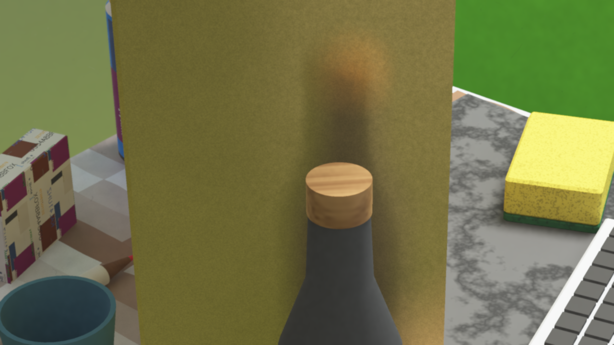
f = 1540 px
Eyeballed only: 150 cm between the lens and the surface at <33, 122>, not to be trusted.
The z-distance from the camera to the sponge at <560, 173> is 107 cm.
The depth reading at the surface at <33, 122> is 254 cm.
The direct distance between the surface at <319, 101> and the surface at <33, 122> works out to 185 cm.
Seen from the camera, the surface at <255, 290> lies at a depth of 80 cm.
